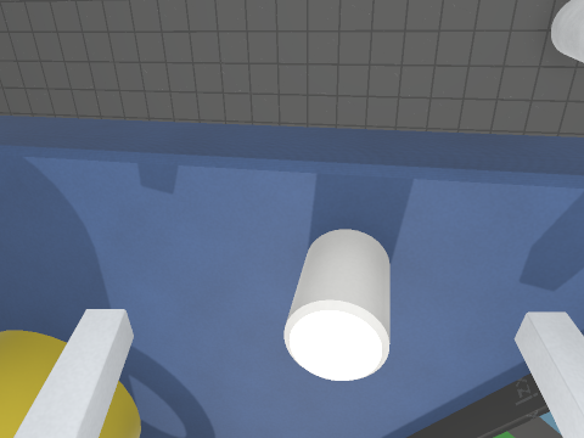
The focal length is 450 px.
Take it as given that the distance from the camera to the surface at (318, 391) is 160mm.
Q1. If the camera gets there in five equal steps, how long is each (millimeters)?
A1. 32mm

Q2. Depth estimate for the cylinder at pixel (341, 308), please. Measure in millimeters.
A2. about 97mm

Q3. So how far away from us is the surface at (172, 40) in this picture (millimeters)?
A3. about 1018mm

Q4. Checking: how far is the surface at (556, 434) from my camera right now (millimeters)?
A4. about 130mm

